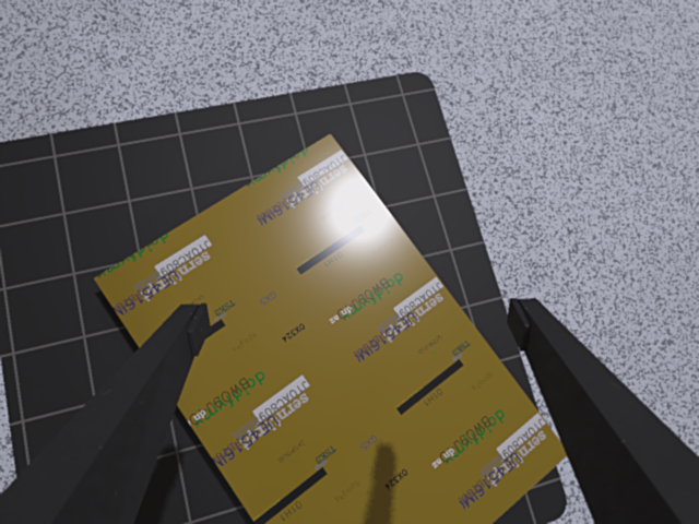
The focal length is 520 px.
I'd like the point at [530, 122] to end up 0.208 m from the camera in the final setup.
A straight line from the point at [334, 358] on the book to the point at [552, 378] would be 0.159 m long.
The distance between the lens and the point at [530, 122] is 0.345 m.
